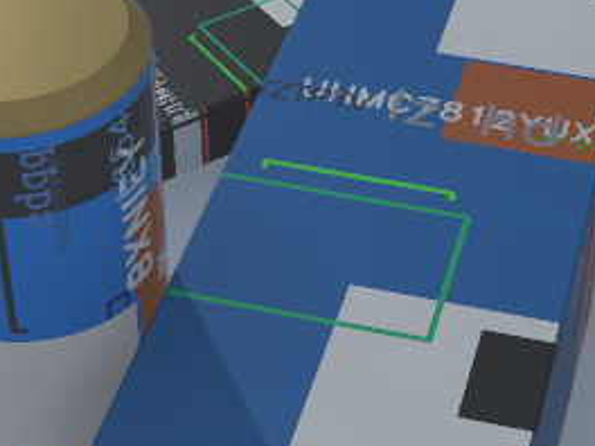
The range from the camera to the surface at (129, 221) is 35.5 cm.
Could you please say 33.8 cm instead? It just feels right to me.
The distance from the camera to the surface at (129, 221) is 35.5 cm.
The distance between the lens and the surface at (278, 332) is 37.1 cm.
